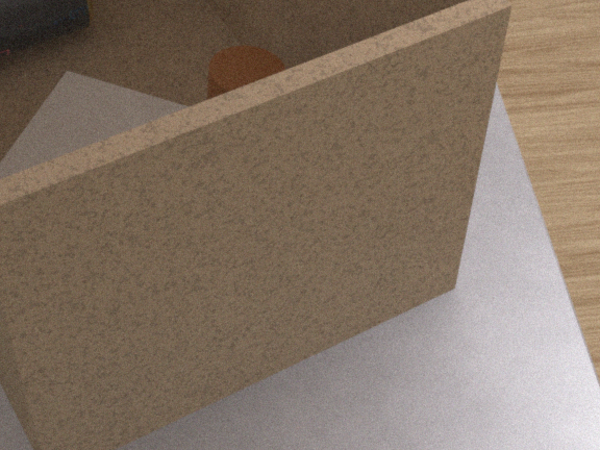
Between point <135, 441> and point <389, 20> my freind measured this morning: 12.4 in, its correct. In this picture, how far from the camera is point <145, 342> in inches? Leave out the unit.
29.2
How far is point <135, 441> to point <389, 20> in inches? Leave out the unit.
12.4
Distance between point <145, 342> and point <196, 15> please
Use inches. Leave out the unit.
16.2
